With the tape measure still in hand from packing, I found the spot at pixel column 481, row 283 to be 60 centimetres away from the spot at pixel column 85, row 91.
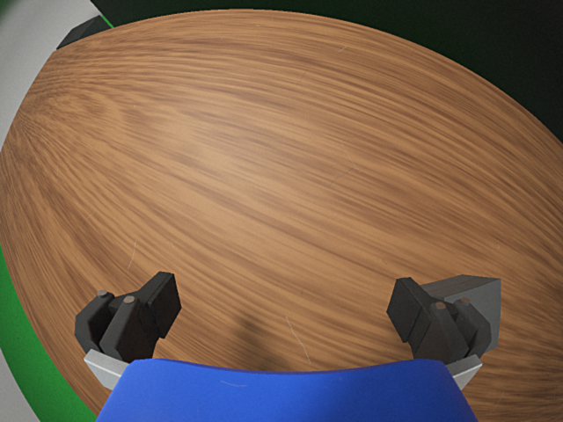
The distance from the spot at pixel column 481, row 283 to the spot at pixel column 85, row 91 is 60 centimetres.
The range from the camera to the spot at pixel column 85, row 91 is 28.1 centimetres.
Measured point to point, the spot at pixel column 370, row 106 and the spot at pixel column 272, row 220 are 13.8 centimetres apart.
